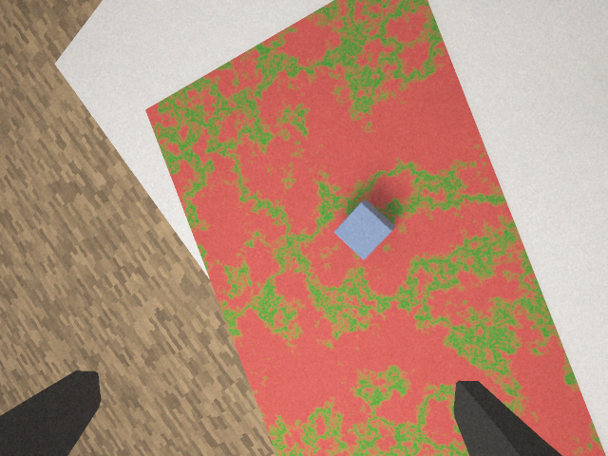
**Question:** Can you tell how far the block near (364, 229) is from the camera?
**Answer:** 353 mm.

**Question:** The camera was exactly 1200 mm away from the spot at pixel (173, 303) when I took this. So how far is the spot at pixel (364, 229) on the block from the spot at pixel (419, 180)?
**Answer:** 72 mm.

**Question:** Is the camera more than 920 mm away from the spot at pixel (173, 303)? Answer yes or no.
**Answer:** Yes.

